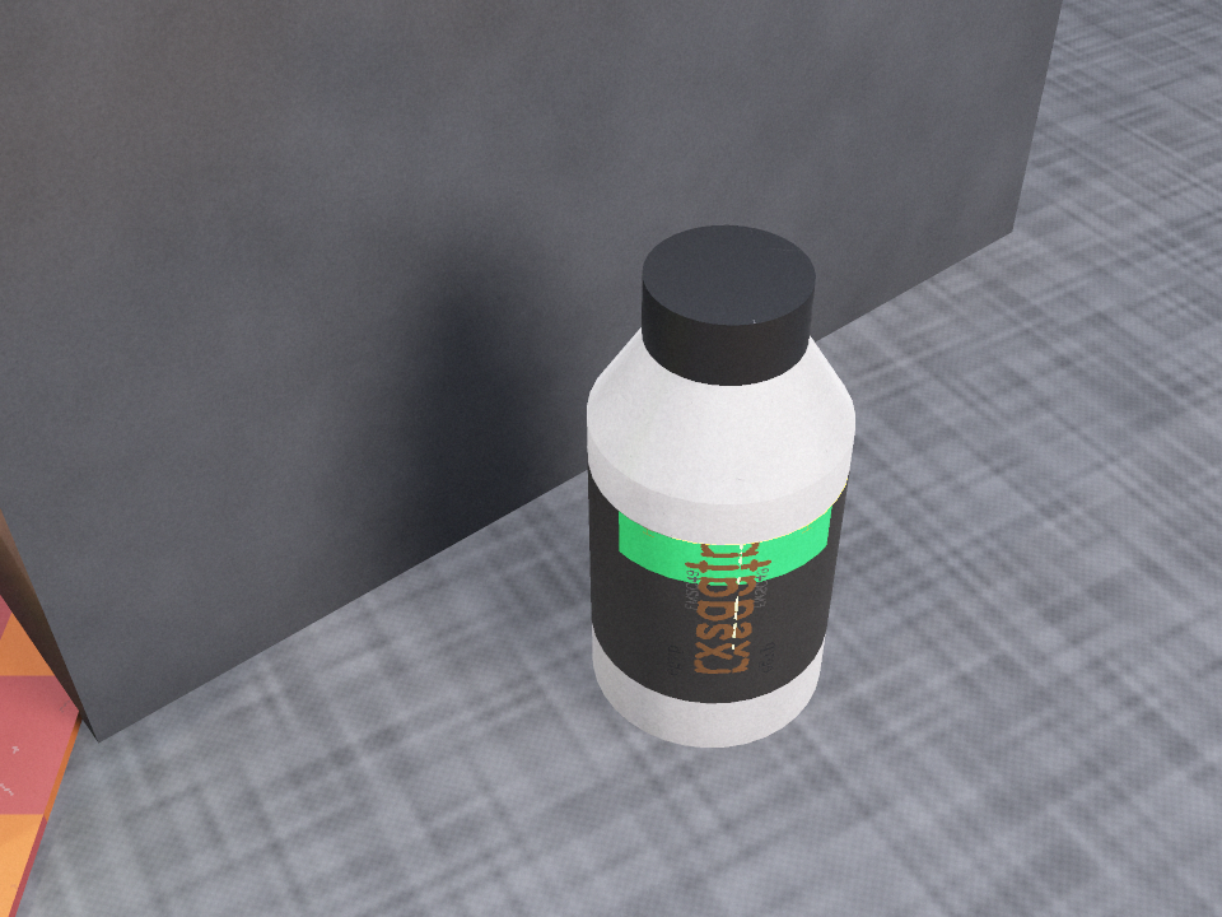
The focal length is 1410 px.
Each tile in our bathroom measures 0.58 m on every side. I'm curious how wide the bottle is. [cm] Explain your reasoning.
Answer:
Distance from the camera ≈ 26.4 cm
Opposite edges: (588, 486), (847, 486)
Apparent size = 847 - 588 = 259 px
True size = distance from the camera · apparent size / focal length = 26.4 · 259 / 1410 = 4.8 cm
